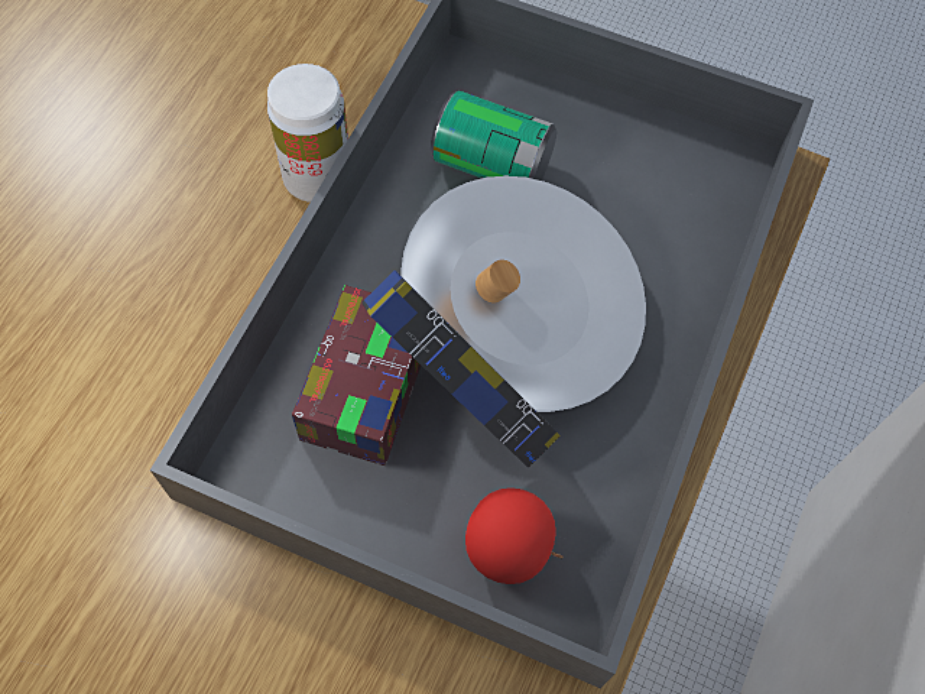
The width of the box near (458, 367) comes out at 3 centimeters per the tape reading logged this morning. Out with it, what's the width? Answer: 3 centimeters.
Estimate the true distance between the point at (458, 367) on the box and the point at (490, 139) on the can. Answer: 22.8 centimeters.
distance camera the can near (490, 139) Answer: 80.3 centimeters.
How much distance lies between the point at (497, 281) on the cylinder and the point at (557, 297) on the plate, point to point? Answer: 6.1 centimeters.
